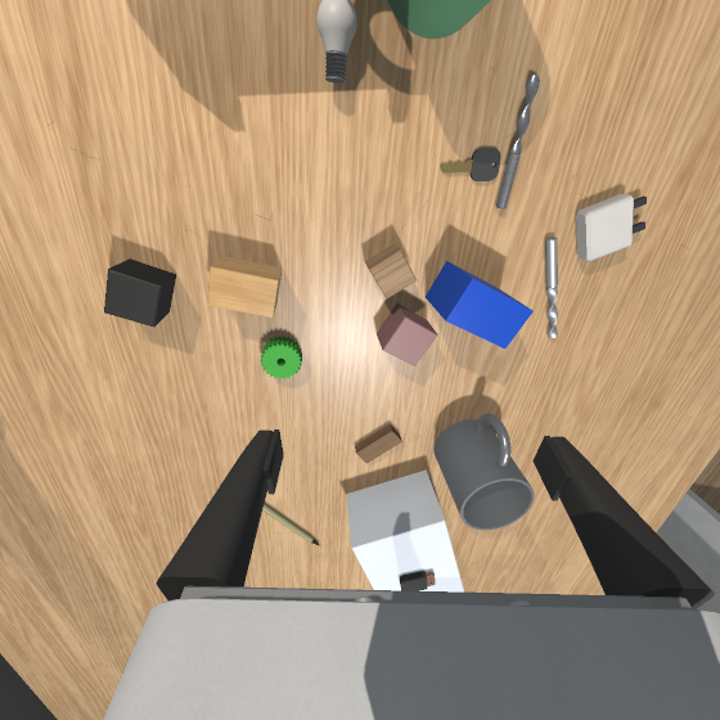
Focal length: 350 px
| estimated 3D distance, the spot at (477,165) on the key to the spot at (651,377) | 33.5 cm |
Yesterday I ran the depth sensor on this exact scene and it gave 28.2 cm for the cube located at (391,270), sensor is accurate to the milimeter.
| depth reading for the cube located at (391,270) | 28.2 cm |
